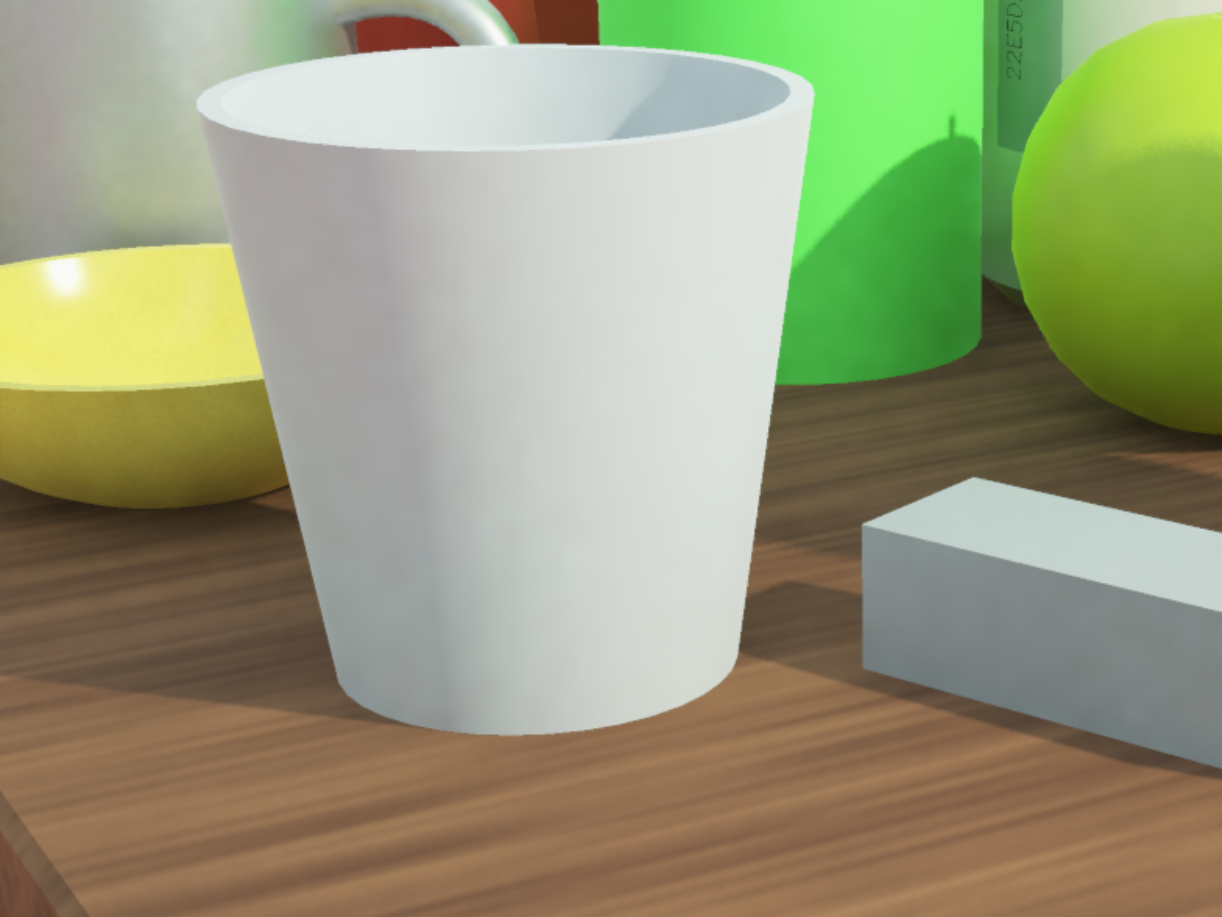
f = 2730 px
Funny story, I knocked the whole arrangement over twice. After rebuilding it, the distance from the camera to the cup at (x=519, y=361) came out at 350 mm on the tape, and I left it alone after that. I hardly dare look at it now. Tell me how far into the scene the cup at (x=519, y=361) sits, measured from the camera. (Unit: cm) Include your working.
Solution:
Distance from the camera = 35.0 cm (your figure)
There's nothing to calculate: the depth is 35.0 cm.
